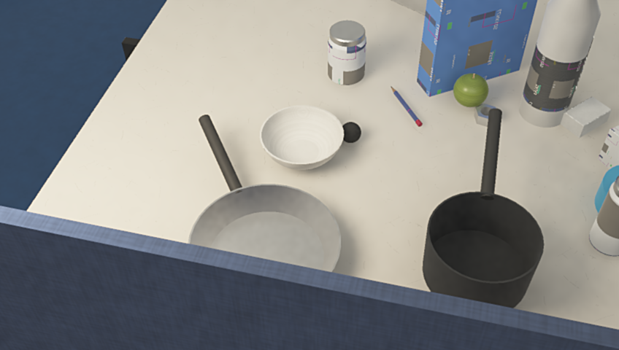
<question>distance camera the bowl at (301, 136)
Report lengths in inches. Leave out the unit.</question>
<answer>52</answer>
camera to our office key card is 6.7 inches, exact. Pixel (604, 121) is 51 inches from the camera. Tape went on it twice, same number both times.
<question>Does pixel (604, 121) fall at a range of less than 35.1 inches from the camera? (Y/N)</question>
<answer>N</answer>
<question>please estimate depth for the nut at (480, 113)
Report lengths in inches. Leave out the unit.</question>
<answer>51</answer>
